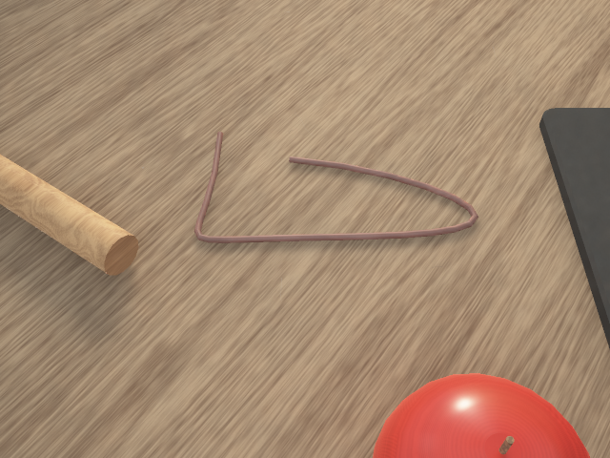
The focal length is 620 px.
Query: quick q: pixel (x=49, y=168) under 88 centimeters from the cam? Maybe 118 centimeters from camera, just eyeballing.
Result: Yes
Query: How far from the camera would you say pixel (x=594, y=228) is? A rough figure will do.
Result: 35 centimeters
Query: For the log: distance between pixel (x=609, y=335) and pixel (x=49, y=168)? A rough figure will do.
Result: 34 centimeters
